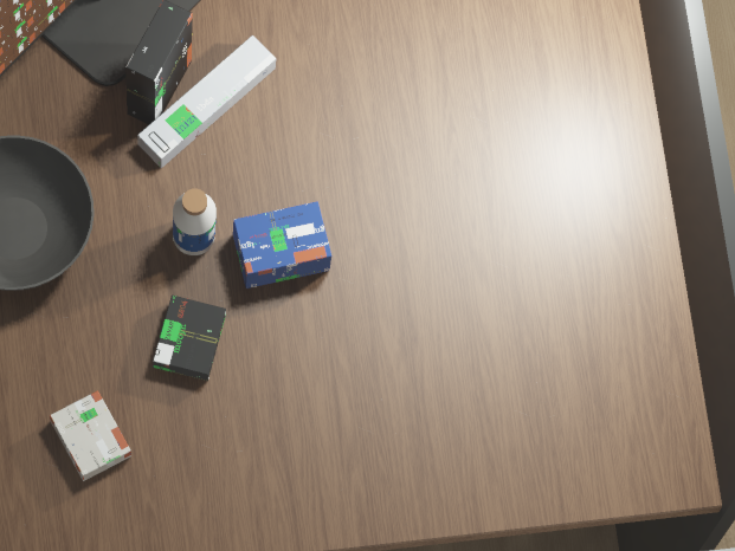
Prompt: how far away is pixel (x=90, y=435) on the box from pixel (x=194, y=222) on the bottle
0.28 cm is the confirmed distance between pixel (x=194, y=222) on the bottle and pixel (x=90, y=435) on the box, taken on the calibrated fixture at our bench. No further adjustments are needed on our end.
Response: I think there's been a mix-up: it looks like 0.28 meters, not 0.28 cm.

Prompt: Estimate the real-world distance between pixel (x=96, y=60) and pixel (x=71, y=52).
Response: Roughly 0.03 meters.

